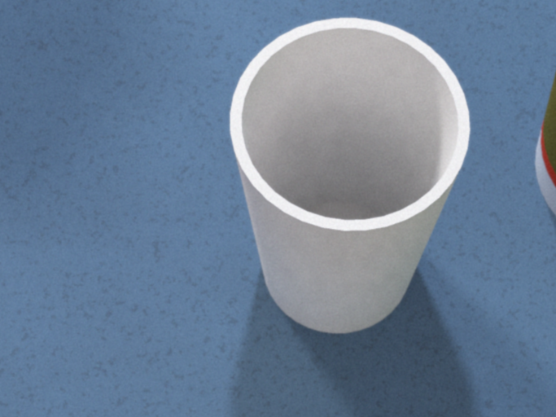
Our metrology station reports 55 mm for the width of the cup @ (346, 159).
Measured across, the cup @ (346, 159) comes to 55 mm.
